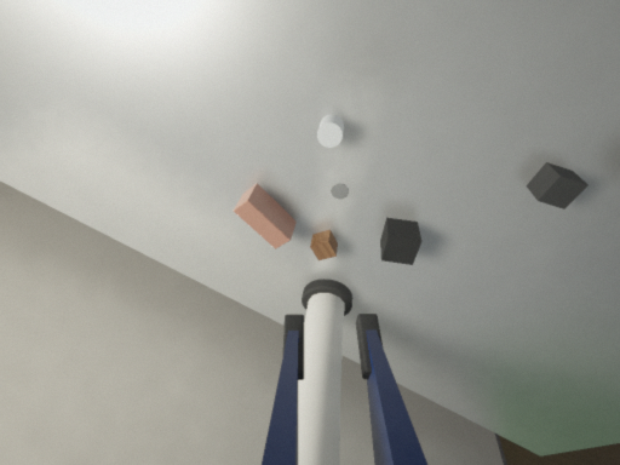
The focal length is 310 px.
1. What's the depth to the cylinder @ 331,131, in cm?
approximately 33.4 cm
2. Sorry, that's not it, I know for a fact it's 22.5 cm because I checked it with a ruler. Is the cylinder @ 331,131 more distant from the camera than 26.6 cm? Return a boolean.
false
